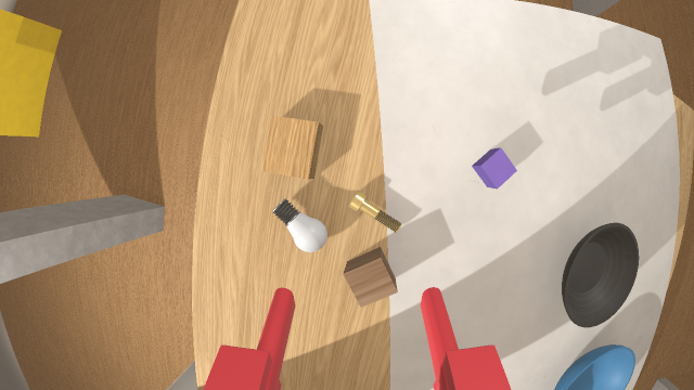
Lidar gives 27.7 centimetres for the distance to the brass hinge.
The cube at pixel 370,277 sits 21.8 centimetres from the camera.
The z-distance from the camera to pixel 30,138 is 128.3 centimetres.
